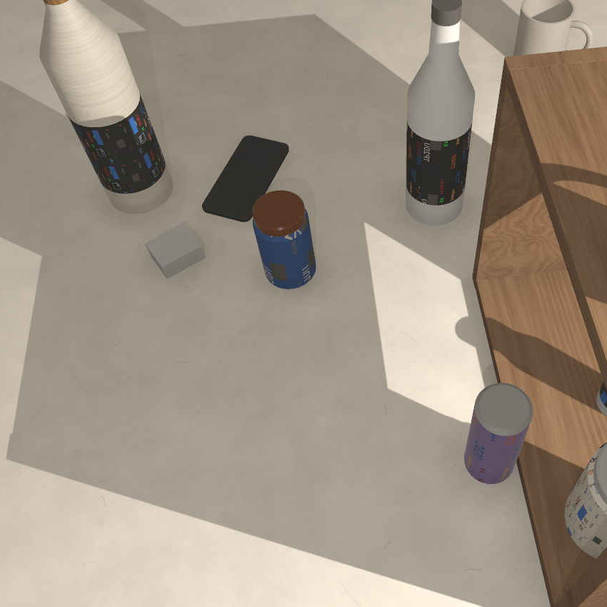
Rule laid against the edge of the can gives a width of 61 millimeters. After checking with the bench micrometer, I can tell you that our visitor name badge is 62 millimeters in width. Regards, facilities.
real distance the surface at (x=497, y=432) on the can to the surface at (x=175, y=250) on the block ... 587 millimeters.
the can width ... 61 millimeters.
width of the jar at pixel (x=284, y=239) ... 76 millimeters.
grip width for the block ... 72 millimeters.
